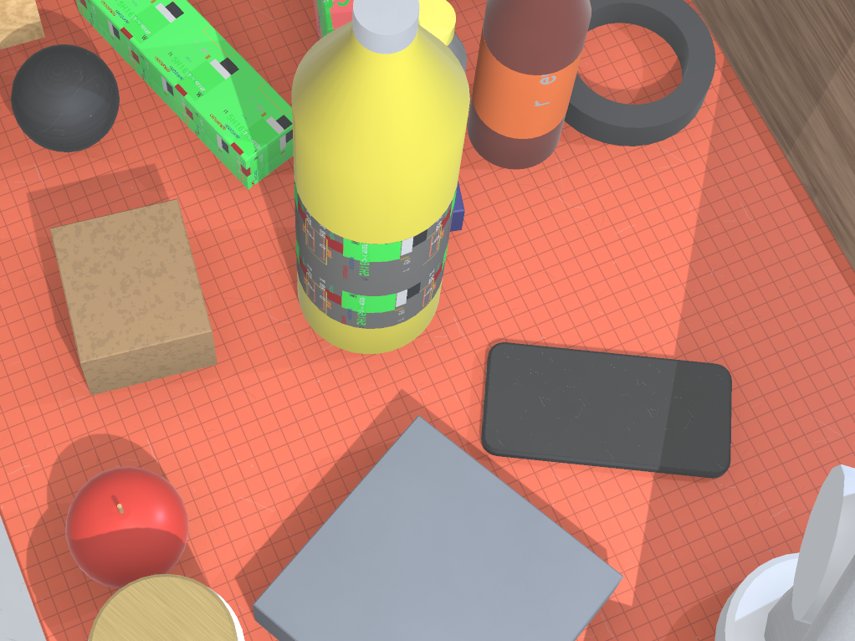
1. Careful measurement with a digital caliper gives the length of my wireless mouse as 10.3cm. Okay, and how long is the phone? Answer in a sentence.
The longest visible dimension of the phone is 14.6cm.
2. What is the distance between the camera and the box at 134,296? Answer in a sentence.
The camera sees the box at 134,296 at a depth of 99.5cm.
